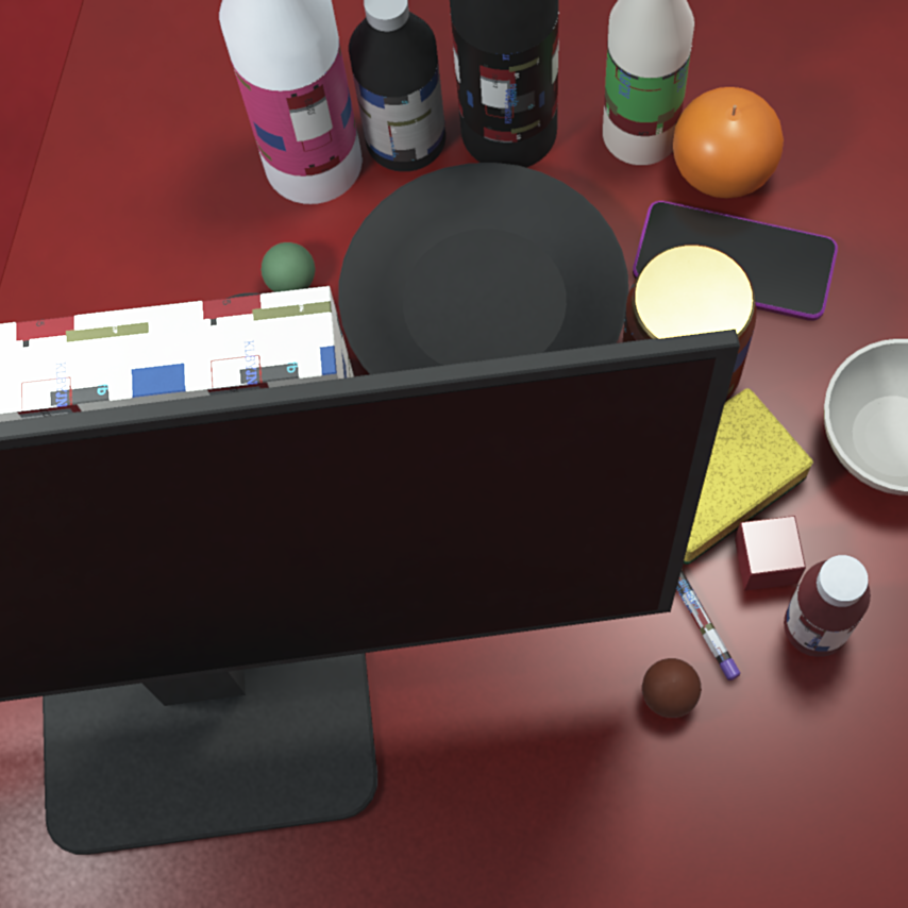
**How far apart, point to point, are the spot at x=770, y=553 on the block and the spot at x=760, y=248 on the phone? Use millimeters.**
254

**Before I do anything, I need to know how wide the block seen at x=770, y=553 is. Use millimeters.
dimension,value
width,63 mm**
63

